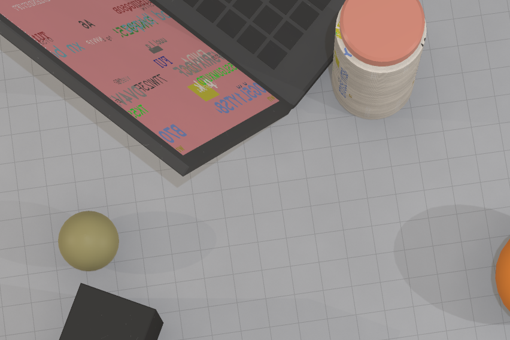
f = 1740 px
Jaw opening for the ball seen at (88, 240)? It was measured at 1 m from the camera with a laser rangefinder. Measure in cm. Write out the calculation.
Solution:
Depth = 100.0 cm (from the question)
Edges: (67, 219), (109, 262)
Size in pixels = sqrt((109 - 67)**2 + (262 - 219)**2) = 60 px
Real size = depth * size in pixels / focal length = 100.0 * 60 / 1740 = 3.4 cm
